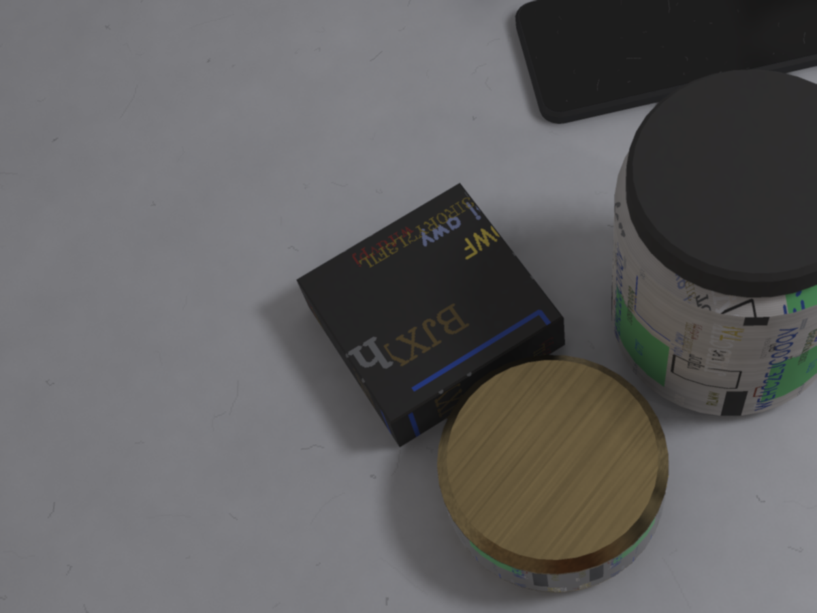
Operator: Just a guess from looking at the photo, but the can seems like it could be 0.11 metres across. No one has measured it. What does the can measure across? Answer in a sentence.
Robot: The can measures 0.084 metres across.
